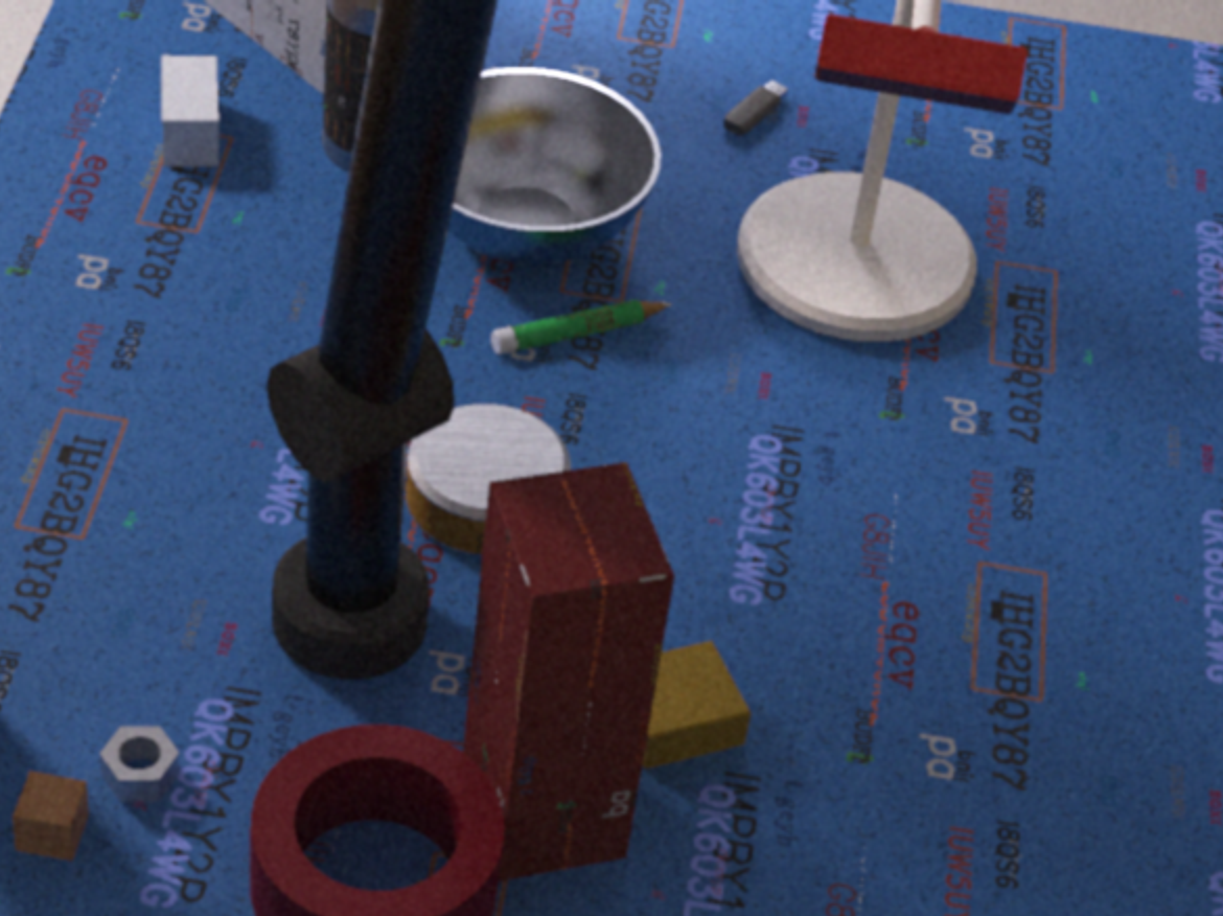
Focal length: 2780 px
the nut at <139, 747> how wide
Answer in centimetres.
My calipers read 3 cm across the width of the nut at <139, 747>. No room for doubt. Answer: 3 cm
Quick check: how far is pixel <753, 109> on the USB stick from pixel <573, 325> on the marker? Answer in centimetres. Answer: 20 cm
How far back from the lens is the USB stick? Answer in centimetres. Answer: 142 cm
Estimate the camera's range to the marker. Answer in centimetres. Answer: 129 cm
